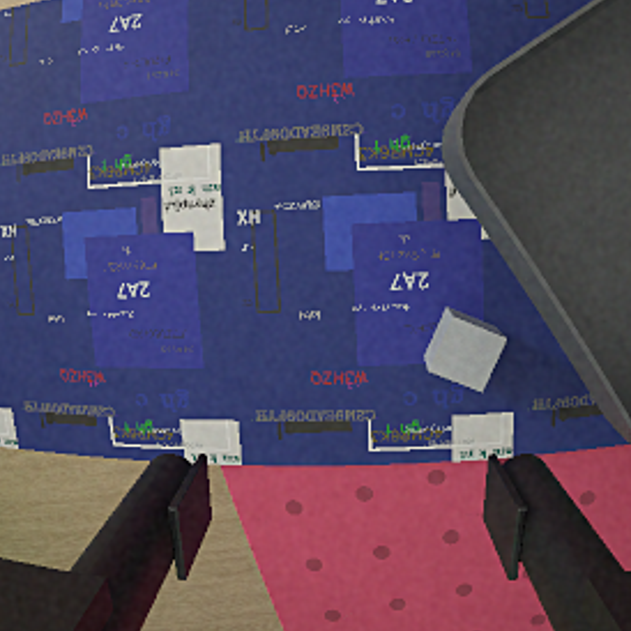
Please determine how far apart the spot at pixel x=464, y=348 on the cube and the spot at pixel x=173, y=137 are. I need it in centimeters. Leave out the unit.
20.3
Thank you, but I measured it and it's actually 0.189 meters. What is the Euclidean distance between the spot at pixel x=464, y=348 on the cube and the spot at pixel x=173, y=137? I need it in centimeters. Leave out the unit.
18.9
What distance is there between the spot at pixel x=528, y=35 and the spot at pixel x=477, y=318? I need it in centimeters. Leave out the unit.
15.5
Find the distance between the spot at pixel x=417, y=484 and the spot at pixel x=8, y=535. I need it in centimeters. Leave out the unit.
126.5
